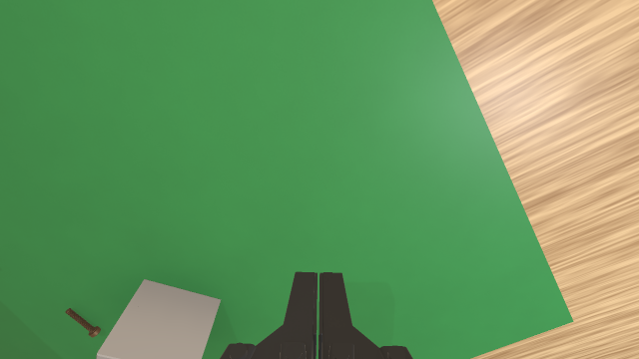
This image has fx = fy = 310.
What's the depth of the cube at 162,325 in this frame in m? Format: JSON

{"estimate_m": 0.197}

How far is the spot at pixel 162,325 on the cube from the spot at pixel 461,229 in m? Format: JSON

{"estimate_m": 0.201}

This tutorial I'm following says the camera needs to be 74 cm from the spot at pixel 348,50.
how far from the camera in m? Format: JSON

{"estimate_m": 0.147}

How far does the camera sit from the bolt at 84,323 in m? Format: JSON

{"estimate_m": 0.235}

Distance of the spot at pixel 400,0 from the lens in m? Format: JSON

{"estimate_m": 0.137}

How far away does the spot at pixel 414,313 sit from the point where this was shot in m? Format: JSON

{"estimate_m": 0.239}

